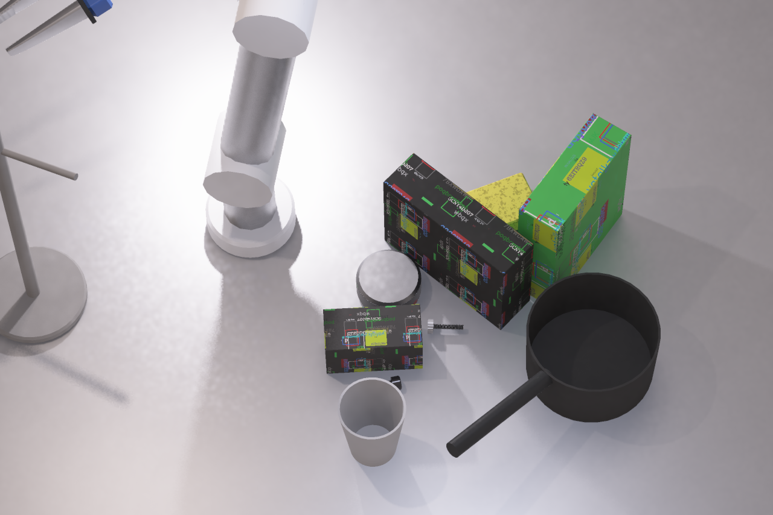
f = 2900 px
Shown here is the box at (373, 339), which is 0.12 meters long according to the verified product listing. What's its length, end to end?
0.12 meters.
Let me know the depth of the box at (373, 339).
3.6 meters.
